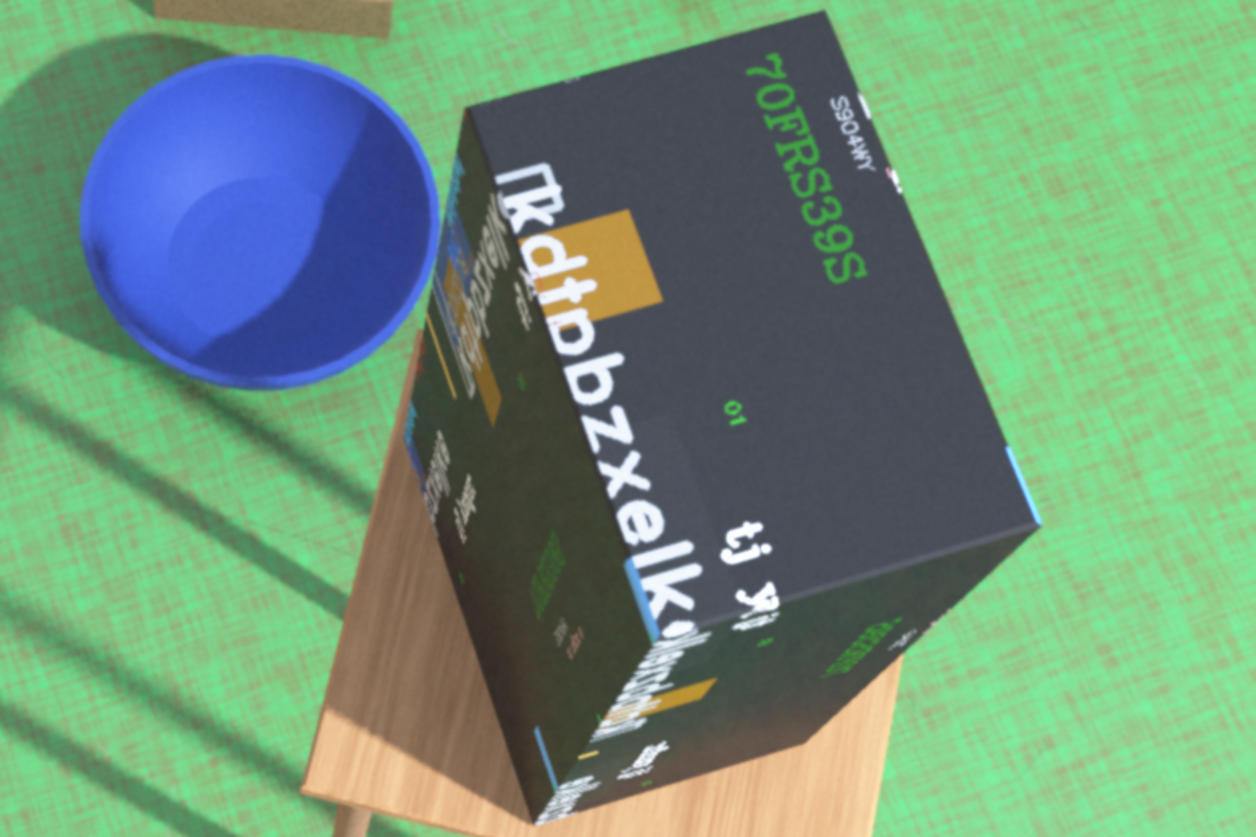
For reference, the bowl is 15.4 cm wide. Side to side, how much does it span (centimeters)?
The width of the bowl is 15.4 cm.
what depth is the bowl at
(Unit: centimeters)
The camera sees the bowl at a depth of 112.3 cm.
